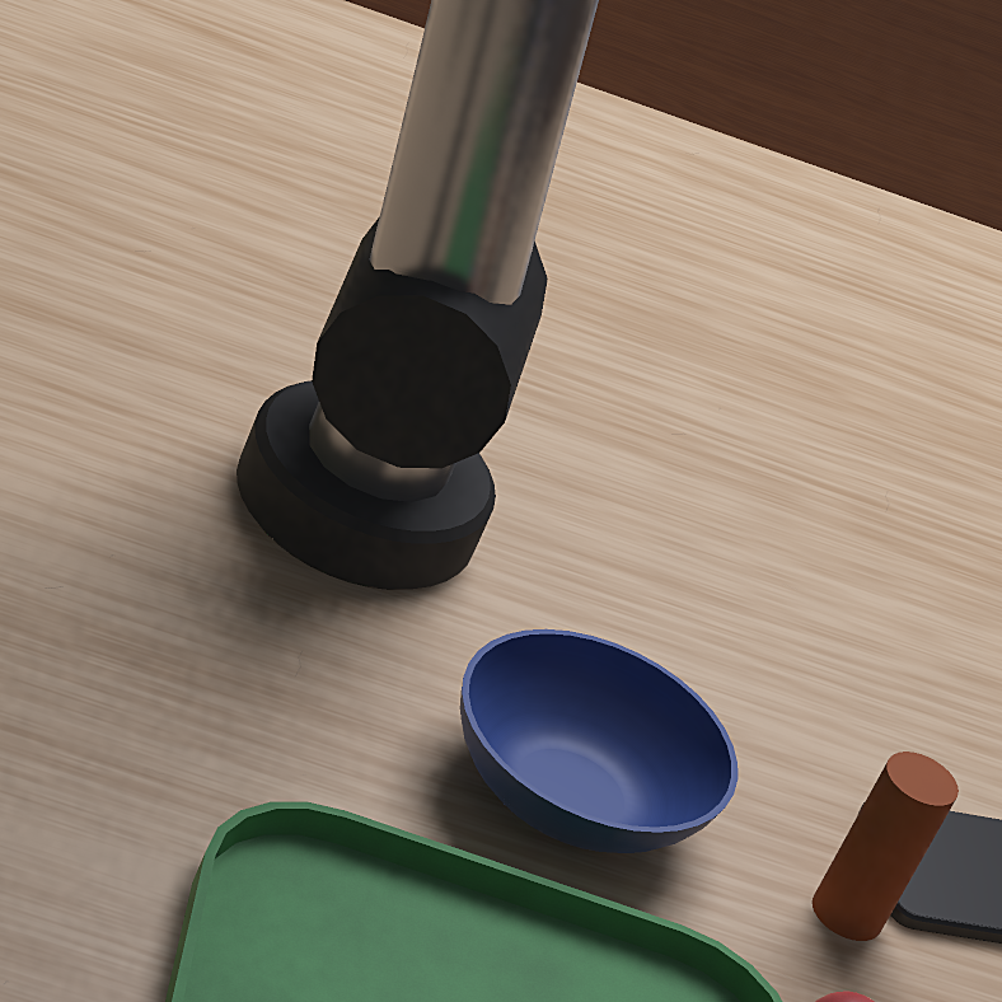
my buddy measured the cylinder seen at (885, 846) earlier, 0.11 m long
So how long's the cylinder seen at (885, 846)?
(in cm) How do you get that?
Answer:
True size = 11.0 cm (given)
So the length is 11.0 cm.
